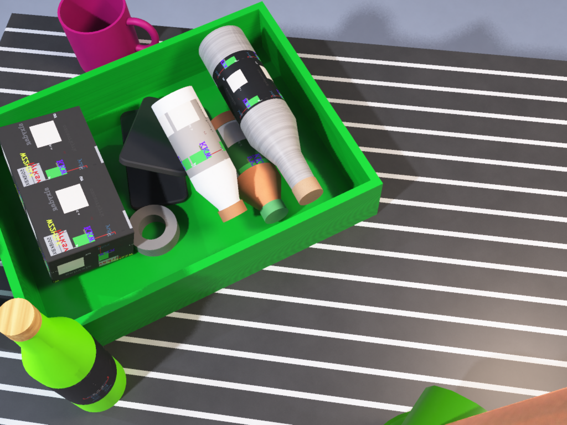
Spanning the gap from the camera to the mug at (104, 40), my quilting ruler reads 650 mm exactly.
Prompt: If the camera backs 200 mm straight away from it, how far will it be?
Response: 850 mm

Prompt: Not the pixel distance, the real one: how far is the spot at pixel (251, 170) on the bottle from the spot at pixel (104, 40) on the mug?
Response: About 200 mm

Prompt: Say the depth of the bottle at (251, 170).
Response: About 593 mm

